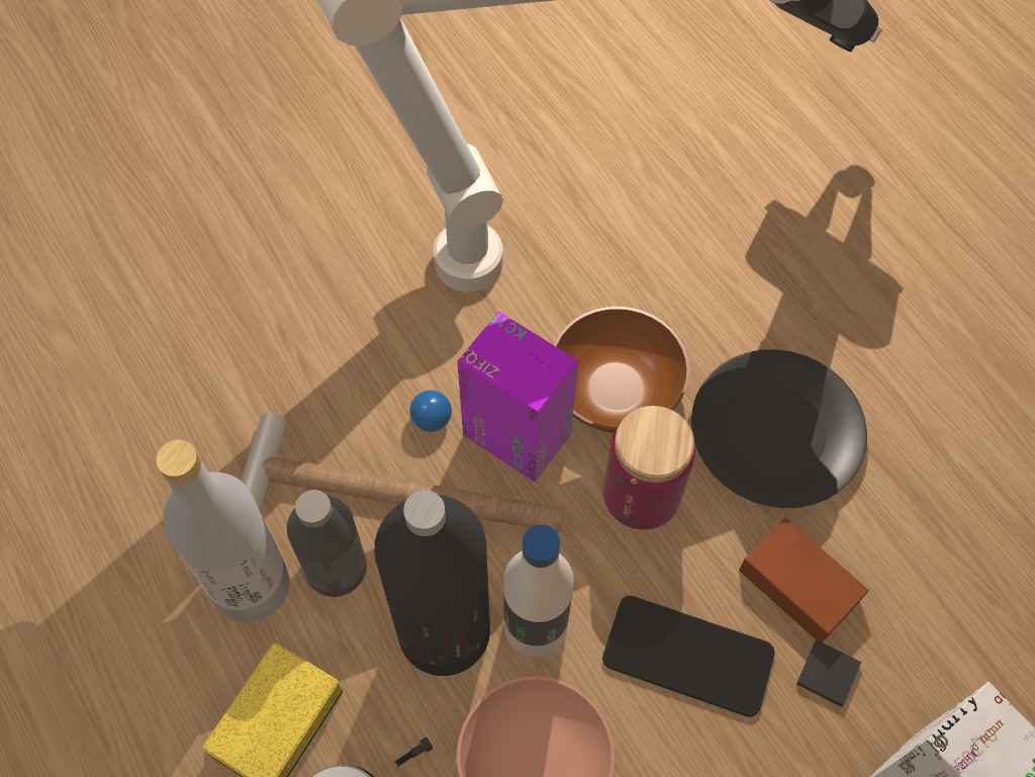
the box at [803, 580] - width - 68 millimetres
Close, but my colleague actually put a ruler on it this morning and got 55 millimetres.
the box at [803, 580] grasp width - 55 millimetres
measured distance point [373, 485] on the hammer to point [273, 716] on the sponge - 194 millimetres
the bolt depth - 908 millimetres
